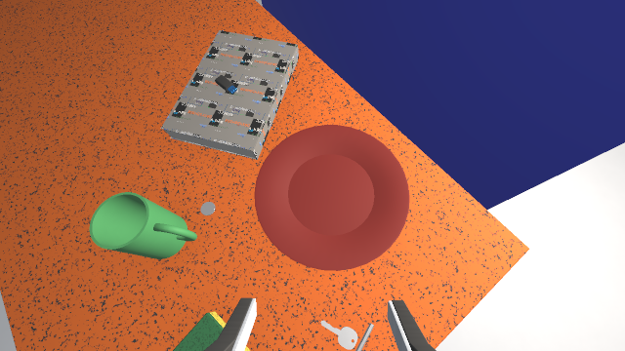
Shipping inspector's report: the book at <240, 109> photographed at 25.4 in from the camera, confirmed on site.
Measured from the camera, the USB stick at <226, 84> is 26 in away.
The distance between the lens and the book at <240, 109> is 25.4 in.
